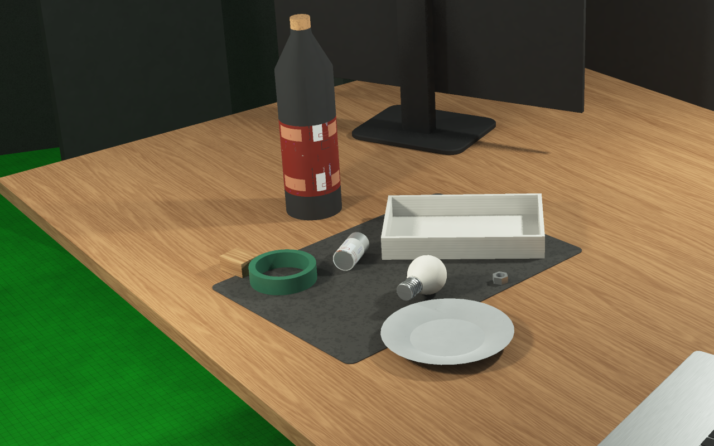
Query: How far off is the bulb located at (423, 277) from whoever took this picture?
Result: 1.8 m
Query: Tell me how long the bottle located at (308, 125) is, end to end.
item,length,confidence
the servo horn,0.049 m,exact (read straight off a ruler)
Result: 0.3 m
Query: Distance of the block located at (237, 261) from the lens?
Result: 1.9 m
